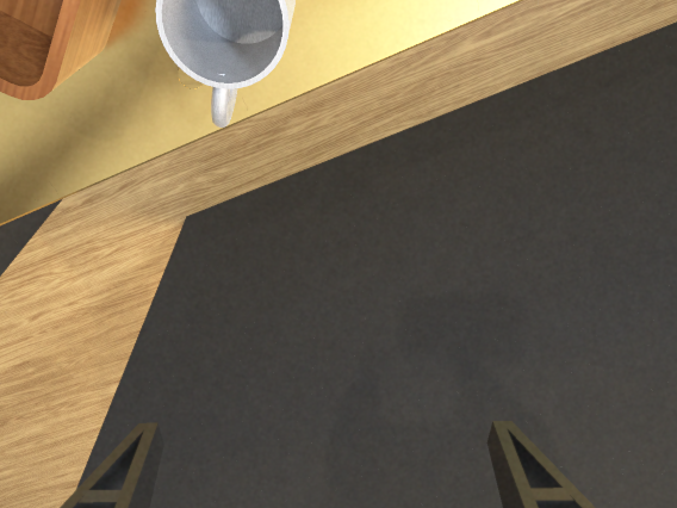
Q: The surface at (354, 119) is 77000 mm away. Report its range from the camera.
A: 77000 mm can't be right. It looks like about 1042 mm.
